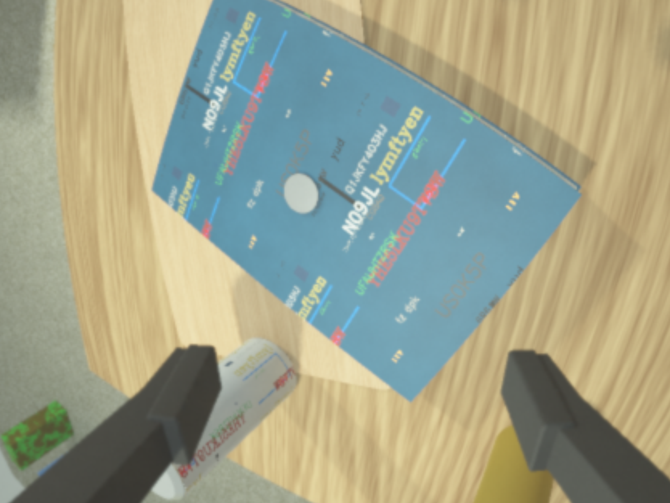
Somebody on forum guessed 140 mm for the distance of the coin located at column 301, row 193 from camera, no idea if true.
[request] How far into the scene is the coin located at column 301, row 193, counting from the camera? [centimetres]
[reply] The depth is 26.7 centimeters.
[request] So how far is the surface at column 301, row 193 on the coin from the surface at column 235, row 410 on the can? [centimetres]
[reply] Approximately 14.2 centimeters.
